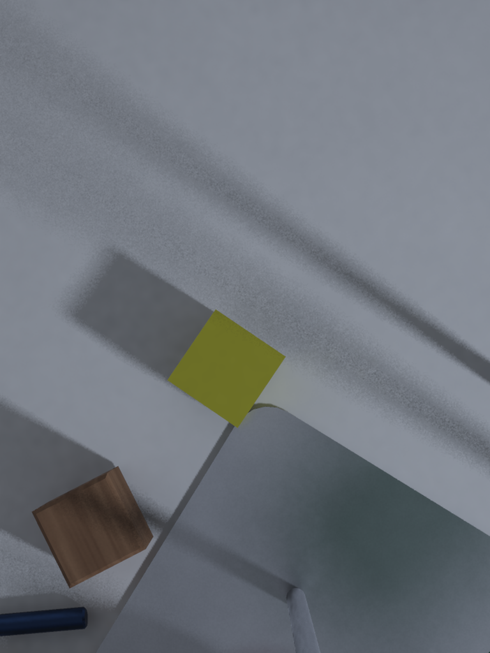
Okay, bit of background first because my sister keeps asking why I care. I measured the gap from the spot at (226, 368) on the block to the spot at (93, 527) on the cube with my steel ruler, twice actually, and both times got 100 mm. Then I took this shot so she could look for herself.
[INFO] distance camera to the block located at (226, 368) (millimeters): 464
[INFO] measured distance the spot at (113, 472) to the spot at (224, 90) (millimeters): 211
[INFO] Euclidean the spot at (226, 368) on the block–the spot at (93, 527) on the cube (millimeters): 100
